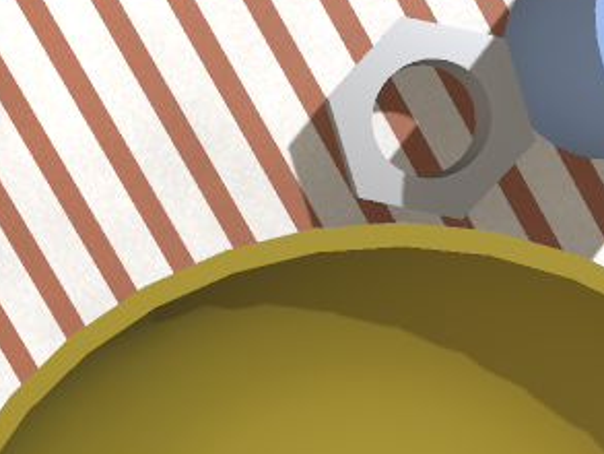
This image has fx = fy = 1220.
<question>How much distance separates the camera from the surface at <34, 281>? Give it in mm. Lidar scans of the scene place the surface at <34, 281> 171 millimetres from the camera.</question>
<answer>171 millimetres</answer>
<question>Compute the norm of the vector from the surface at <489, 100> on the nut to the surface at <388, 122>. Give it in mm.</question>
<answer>17 millimetres</answer>
